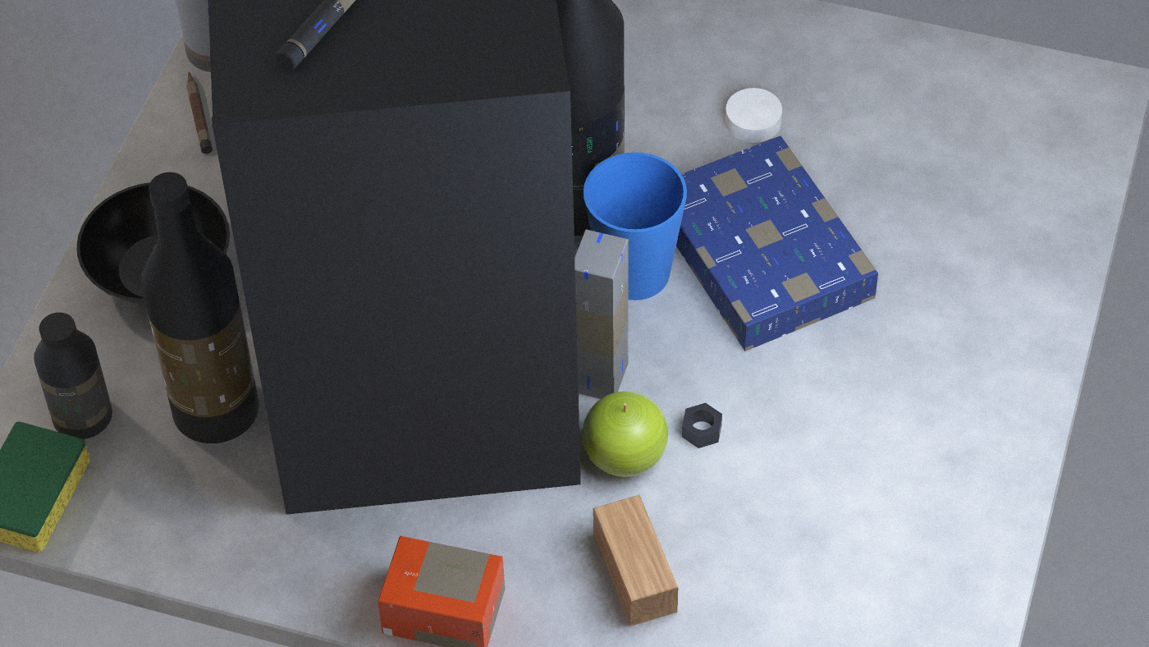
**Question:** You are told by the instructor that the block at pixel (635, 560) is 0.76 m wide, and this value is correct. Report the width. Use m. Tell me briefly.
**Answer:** That 0.76 m doesn't fit this picture. I'd estimate 0.05 m.

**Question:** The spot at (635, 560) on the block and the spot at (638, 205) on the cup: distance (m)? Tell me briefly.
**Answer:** Roughly 0.36 m in a straight line.

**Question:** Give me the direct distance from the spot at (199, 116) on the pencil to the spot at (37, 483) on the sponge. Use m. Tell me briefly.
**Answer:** That's roughly 0.44 m.

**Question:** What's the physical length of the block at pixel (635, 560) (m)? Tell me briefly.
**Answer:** Approximately 0.1 m.

